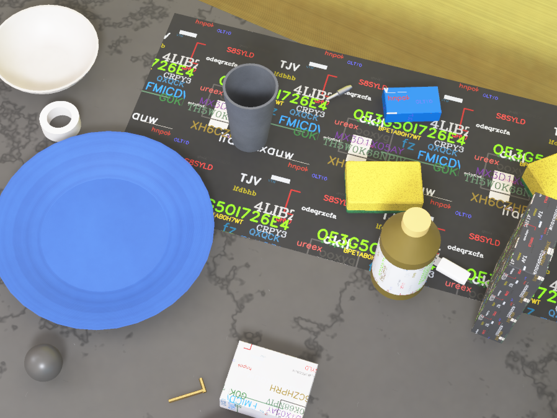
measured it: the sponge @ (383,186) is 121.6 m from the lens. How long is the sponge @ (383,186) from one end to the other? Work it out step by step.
121.6 m can't be right, so I'll go by the picture.
Distance from the camera: about 121.6 cm
Endpoints: (345, 187), (422, 187)
Span in the image = 422 - 345 = 77 px
Focal length: about 1000 px
Actual span = distance from the camera * span in the image / focal length = 121.6 * 77 / 1000 = 9.4 cm
